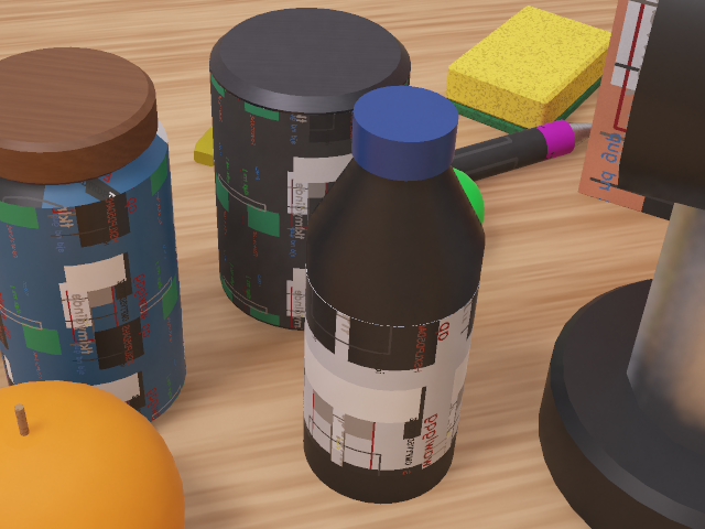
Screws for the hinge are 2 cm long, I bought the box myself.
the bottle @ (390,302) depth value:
32.1 cm
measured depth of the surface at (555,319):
45.8 cm
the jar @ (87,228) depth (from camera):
33.2 cm
